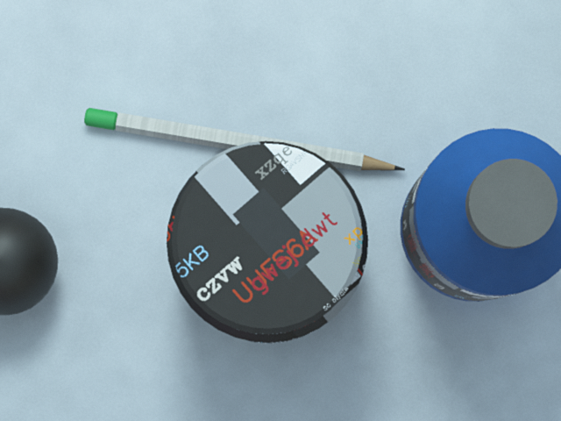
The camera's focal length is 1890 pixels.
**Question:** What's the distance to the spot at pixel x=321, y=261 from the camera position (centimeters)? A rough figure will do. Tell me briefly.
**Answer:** Its depth is about 67 cm.

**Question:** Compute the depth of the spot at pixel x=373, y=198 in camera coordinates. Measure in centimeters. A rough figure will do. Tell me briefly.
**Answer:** The spot at pixel x=373, y=198 sits about 77 cm away.

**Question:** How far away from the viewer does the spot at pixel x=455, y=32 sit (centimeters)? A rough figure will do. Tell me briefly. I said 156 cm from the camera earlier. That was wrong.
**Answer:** Around 78 cm.

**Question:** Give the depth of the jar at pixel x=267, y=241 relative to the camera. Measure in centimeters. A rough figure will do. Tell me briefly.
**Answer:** Roughly 67 cm from the viewpoint.

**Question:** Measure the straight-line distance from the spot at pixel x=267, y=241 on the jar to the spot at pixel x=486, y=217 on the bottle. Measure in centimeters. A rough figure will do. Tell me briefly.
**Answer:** It's about 8 cm.

